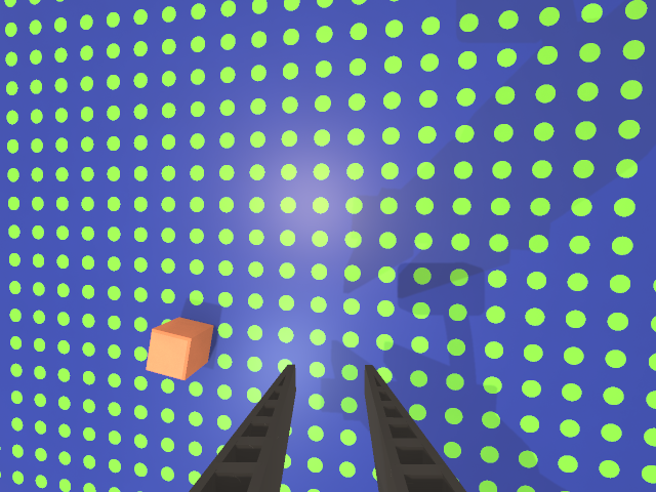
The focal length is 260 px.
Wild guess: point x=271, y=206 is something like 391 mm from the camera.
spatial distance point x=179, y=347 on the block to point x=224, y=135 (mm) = 163
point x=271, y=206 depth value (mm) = 204
